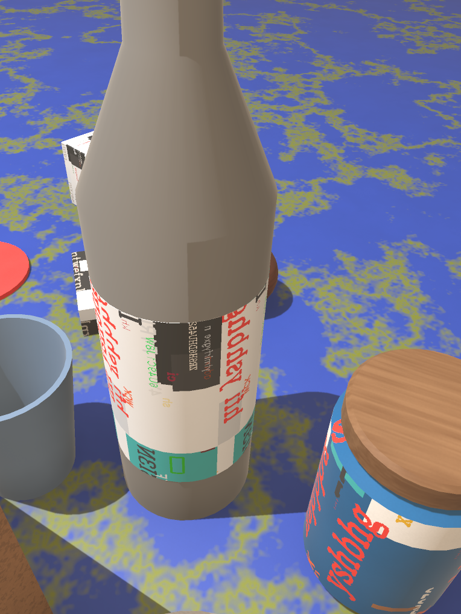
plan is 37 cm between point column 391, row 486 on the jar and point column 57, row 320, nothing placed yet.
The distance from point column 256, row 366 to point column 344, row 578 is 10.7 cm.
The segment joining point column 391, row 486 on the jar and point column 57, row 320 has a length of 29.7 cm.
